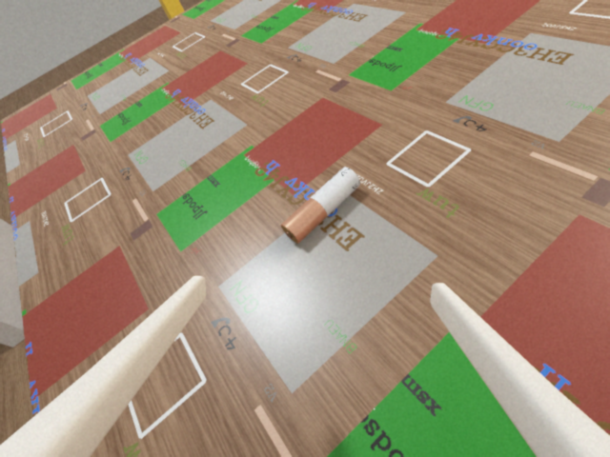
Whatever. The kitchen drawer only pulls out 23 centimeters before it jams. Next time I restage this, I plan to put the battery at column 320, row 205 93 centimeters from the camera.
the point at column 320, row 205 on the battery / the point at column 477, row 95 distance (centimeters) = 17
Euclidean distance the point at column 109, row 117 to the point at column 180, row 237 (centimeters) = 29
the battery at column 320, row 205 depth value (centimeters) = 23
